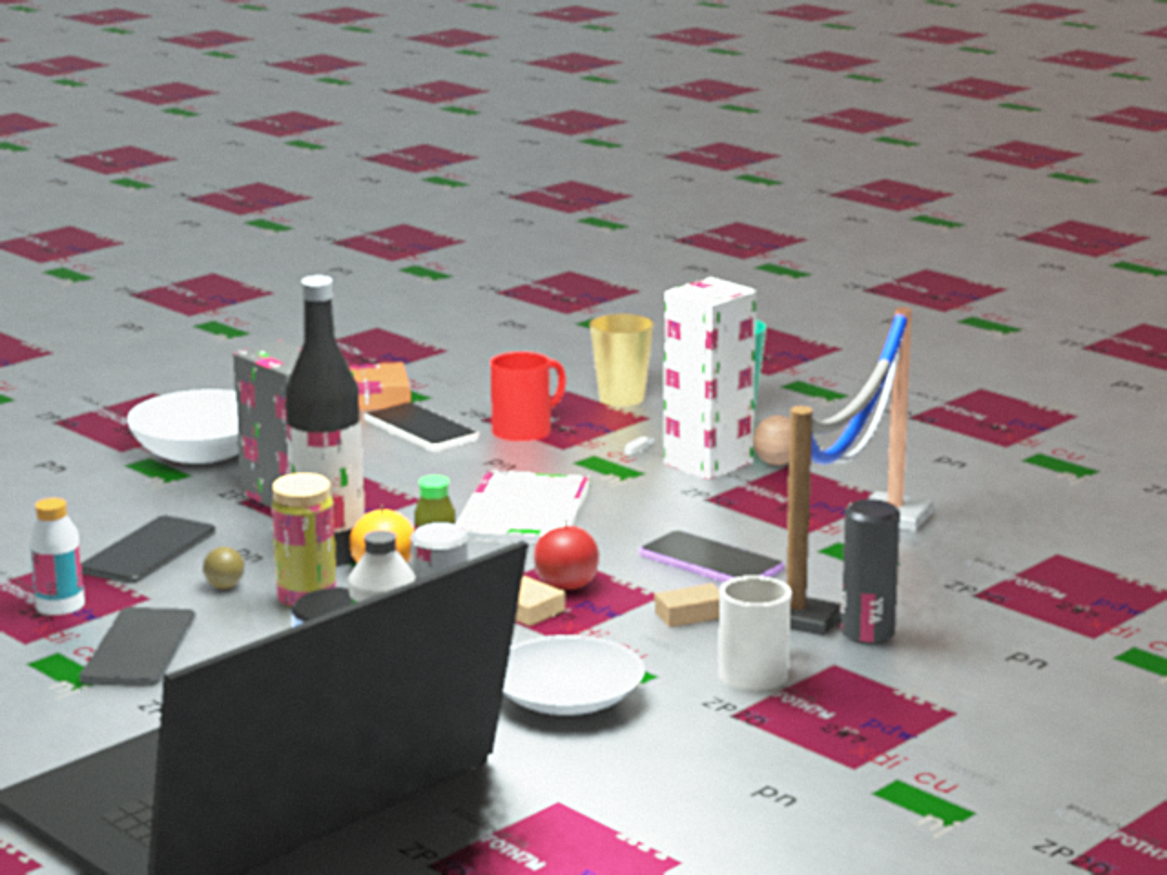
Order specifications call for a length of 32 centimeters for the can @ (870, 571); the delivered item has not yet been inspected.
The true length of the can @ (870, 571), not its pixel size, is 14 centimeters.
